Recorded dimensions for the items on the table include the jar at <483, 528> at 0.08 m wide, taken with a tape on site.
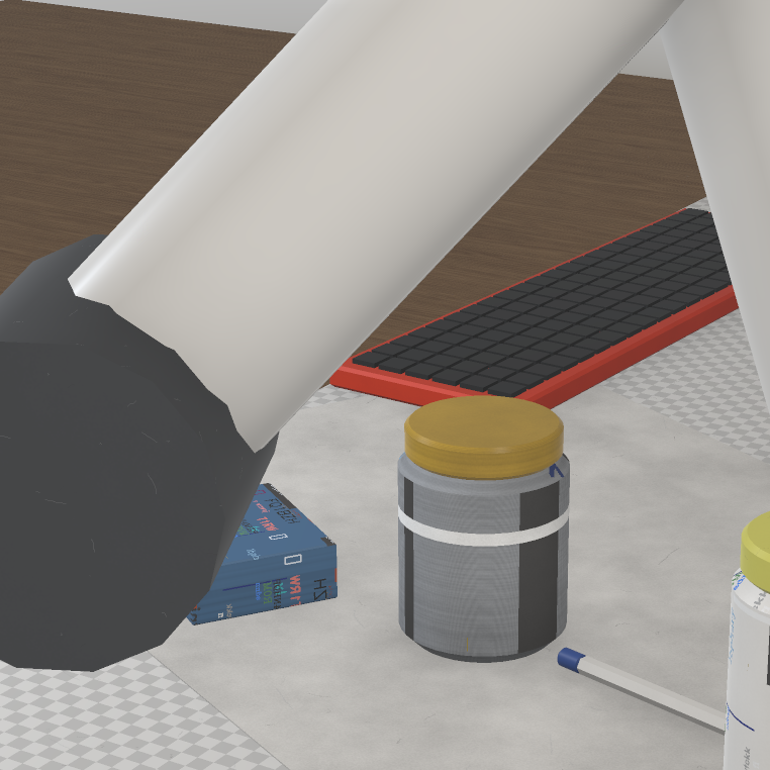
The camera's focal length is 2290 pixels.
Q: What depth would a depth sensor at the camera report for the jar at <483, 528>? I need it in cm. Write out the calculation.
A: True size = 8.0 cm (given)
Endpoints: (398, 529), (568, 529)
Size in pixels = 568 − 398 = 170 px
Depth = focal length × true size / size in pixels = 2290 × 8.0 / 170 = 107.8 cm
